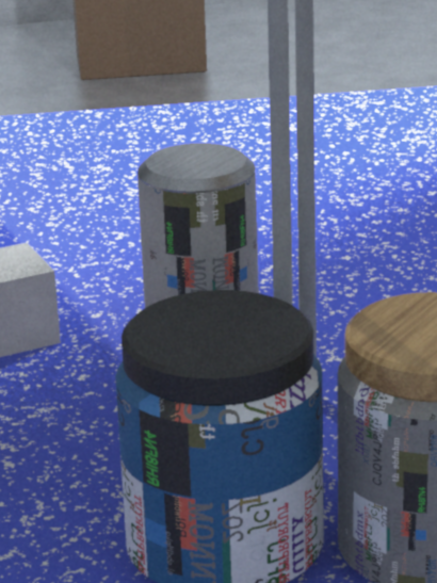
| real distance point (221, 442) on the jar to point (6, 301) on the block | 259 millimeters |
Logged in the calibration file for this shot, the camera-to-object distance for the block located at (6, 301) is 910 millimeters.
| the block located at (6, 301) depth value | 910 millimeters |
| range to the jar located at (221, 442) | 681 millimeters |
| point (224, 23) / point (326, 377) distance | 3142 millimeters |
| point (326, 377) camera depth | 889 millimeters |
